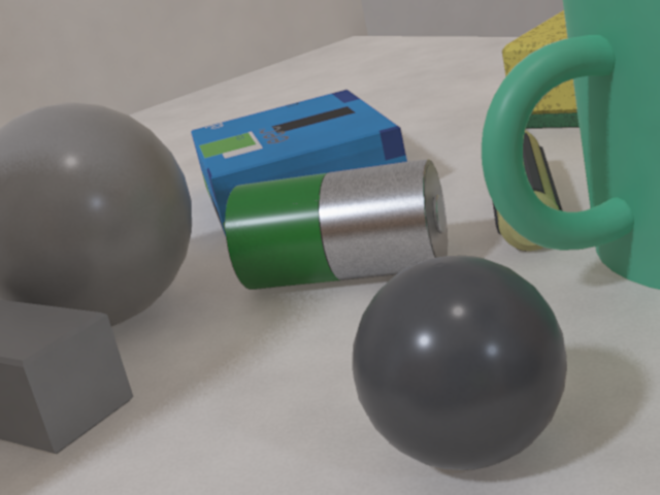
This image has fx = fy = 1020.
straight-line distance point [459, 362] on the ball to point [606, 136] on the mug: 4 inches.
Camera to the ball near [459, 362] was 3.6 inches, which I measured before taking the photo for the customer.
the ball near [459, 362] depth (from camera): 3.6 inches.
